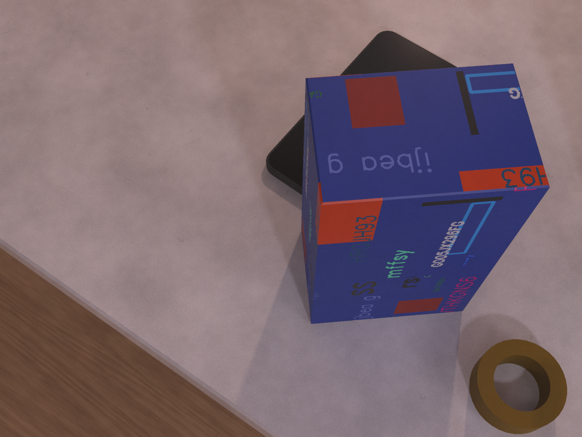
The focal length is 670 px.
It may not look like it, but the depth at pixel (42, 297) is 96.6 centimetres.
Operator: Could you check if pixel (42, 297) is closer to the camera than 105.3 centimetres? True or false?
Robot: True.
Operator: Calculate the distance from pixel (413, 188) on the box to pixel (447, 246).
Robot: 5 centimetres.
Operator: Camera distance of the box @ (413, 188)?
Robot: 22.8 centimetres.
